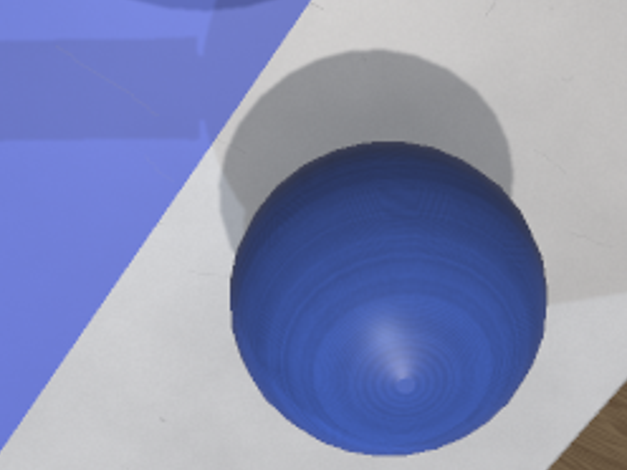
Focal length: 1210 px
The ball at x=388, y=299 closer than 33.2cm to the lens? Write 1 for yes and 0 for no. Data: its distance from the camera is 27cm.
1

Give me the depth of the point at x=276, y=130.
33cm.

